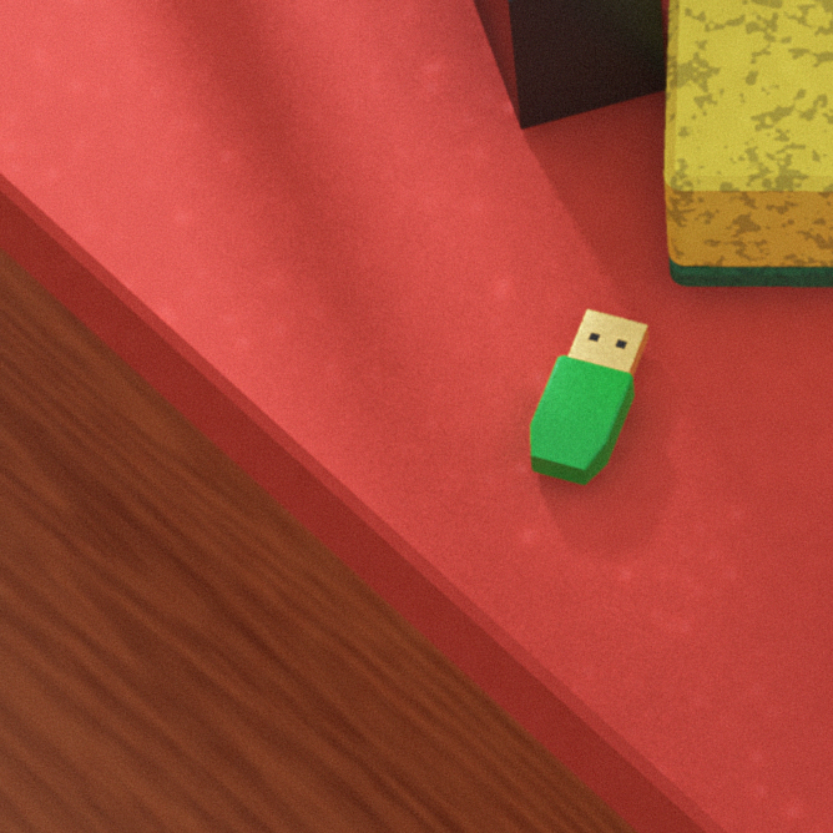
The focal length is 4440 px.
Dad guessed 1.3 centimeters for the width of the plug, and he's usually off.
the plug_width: 1.6 centimeters
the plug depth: 81.5 centimeters
